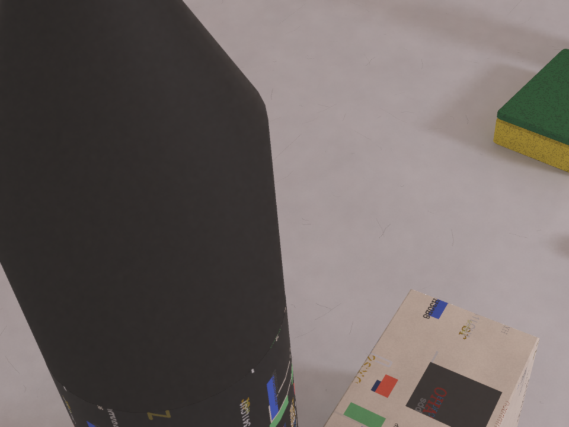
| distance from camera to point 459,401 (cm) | 32.9 |
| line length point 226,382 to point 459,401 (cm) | 12.8 |
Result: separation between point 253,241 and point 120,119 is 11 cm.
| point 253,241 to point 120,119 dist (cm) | 11 |
